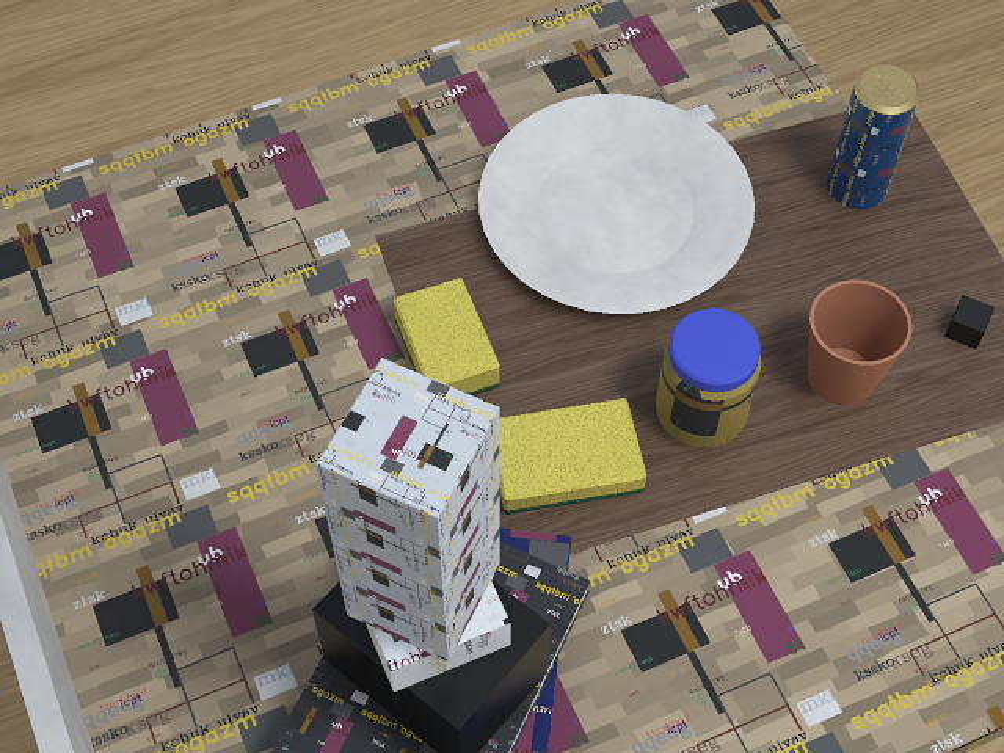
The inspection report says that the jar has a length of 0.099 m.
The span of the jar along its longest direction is 0.099 m.
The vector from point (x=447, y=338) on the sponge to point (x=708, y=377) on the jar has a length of 0.194 m.
